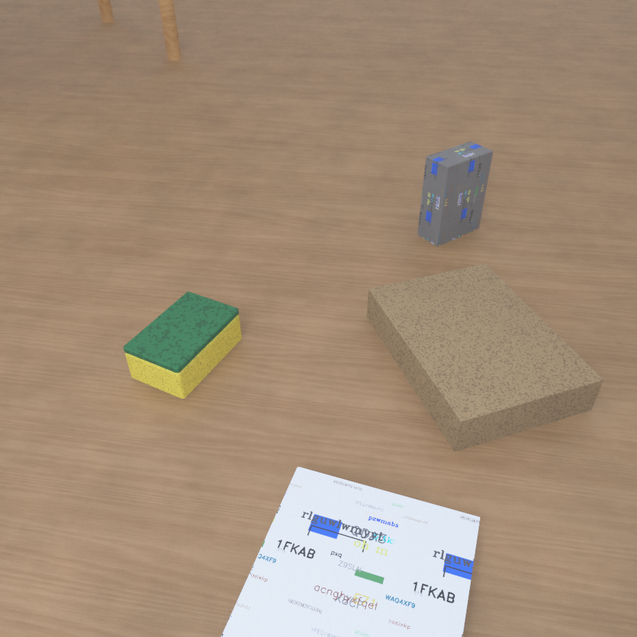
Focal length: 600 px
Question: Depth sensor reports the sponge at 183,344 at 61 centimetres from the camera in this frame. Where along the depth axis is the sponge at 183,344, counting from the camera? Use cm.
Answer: 61 centimetres, as you mentioned.

